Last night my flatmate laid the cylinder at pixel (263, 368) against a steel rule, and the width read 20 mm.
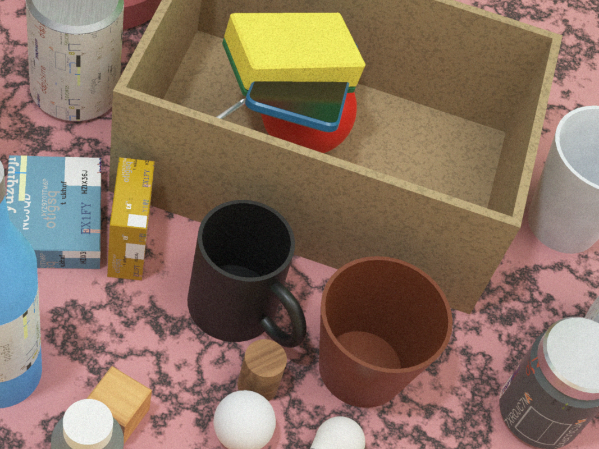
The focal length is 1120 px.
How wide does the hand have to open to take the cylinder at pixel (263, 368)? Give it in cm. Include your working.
True size ≈ 2.0 cm, as given
There's nothing to calculate: the width is 2.0 cm.
